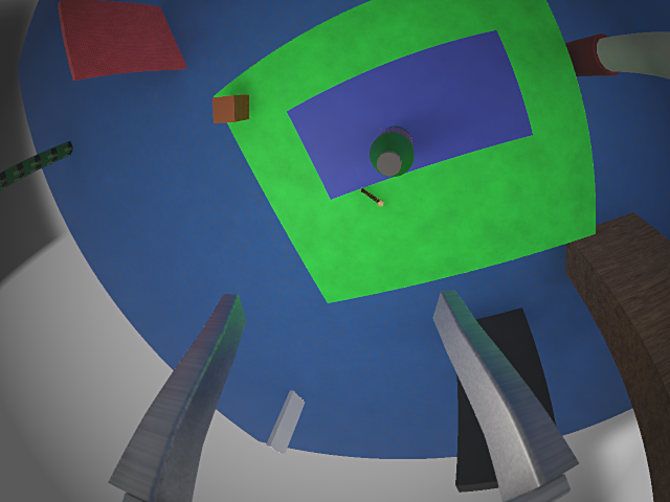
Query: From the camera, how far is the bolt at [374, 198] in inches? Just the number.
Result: 21
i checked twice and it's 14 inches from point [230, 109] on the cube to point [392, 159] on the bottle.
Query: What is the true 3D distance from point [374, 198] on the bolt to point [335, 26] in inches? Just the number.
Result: 13.8
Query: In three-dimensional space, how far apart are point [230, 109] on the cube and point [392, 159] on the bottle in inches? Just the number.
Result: 14
